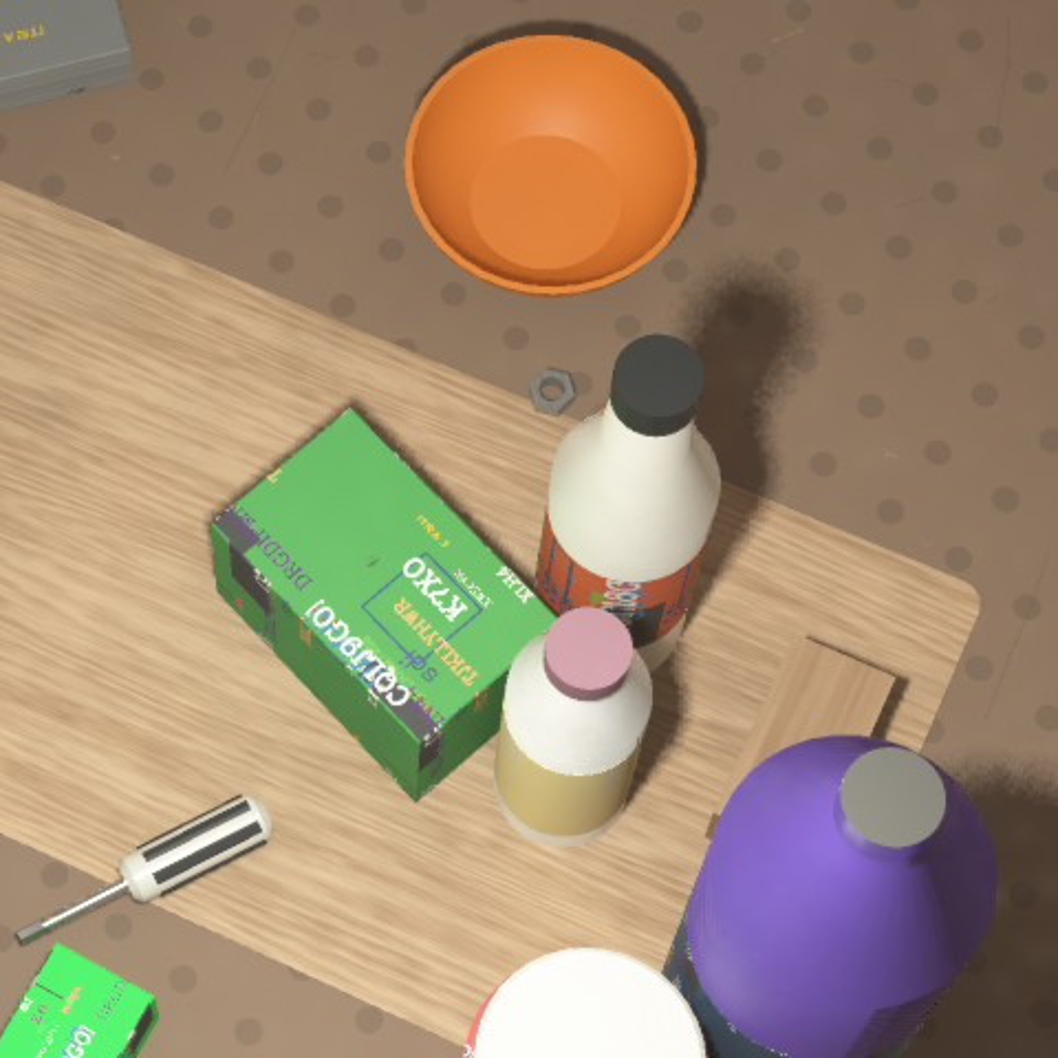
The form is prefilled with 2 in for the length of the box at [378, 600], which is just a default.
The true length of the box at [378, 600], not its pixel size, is 5.1 in.
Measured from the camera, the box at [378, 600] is 49 in away.
